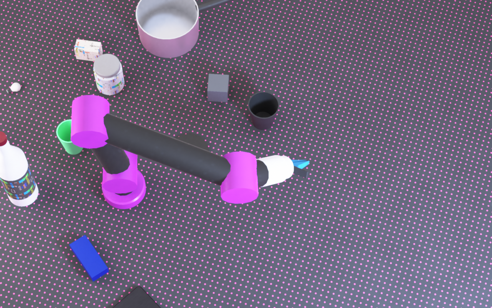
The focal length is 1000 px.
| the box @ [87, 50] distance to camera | 2.68 meters |
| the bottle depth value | 2.37 meters |
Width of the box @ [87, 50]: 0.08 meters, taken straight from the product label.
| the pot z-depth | 2.94 meters |
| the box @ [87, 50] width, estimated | 0.08 meters |
